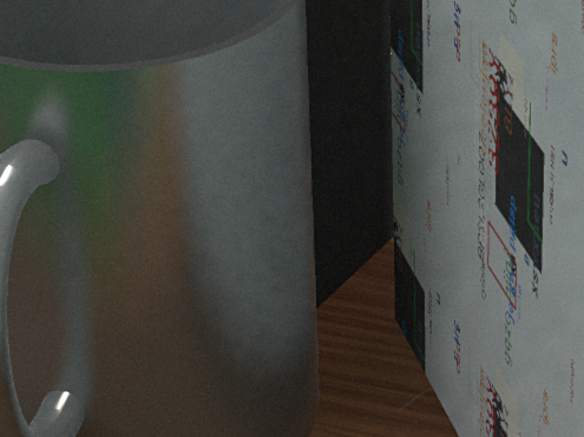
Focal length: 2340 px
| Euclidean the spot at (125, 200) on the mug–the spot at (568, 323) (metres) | 0.1 |
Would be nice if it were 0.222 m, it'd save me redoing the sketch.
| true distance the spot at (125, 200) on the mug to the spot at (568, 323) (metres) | 0.1 |
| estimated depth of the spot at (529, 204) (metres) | 0.473 |
